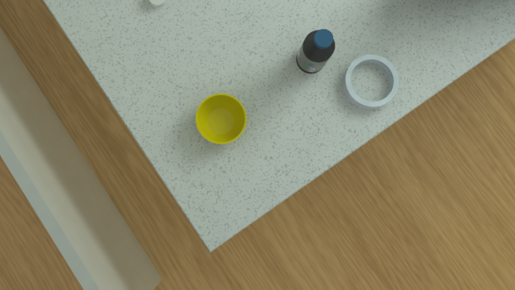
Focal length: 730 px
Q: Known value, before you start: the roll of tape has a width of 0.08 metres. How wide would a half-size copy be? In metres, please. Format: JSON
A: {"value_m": 0.04}
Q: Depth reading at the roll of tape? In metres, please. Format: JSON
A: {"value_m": 1.06}
